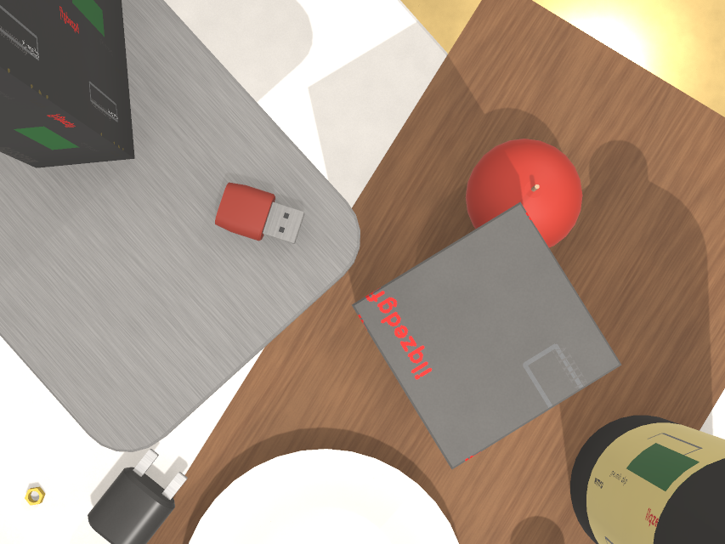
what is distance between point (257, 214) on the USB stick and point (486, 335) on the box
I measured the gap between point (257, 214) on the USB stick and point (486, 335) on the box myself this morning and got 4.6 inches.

4.6 inches.

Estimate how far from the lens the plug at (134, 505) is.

24.6 inches.

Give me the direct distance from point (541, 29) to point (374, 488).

14.2 inches.

